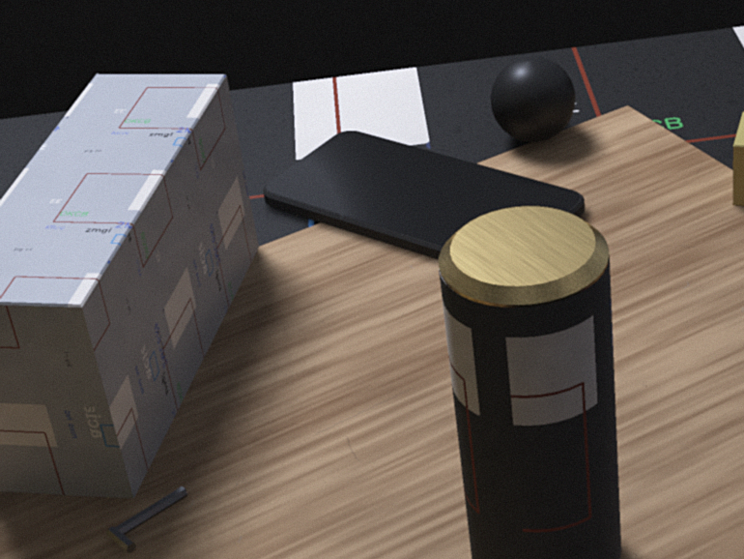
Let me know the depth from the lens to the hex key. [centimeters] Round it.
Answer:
about 61cm
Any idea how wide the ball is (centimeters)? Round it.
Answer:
about 4cm
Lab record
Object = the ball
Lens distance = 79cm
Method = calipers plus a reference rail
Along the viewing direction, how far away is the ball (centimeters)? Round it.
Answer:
79cm
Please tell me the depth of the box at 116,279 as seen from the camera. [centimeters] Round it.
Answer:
about 60cm
